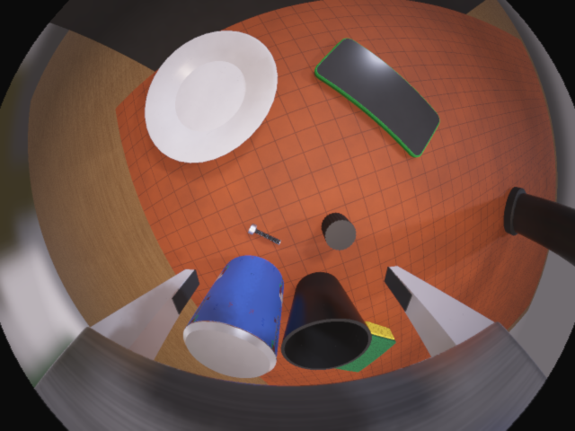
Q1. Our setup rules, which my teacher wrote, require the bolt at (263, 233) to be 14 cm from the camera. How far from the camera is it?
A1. about 19 cm

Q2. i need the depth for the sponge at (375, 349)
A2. about 20 cm

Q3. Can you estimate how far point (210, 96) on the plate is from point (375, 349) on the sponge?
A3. about 38 cm

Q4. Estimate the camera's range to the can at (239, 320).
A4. about 11 cm

